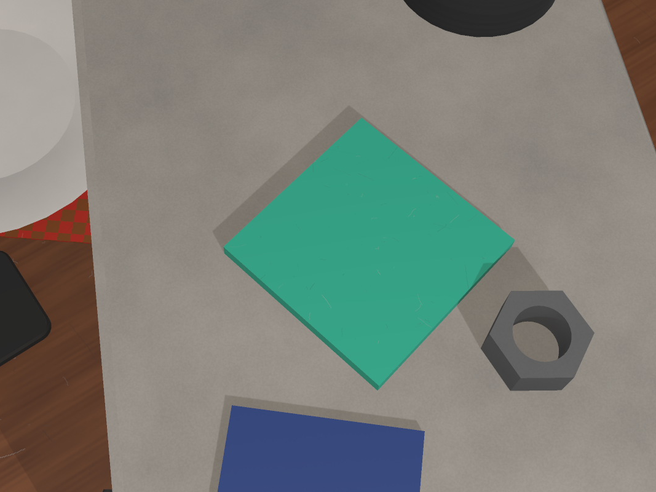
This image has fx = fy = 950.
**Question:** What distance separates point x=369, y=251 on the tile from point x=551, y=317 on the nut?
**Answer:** 70 mm

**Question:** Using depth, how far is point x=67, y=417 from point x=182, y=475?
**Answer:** 296 mm

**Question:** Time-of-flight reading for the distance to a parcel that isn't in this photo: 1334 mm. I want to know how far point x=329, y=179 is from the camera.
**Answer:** 367 mm

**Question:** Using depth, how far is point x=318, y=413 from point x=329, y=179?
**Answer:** 91 mm

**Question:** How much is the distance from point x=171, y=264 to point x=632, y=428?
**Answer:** 178 mm

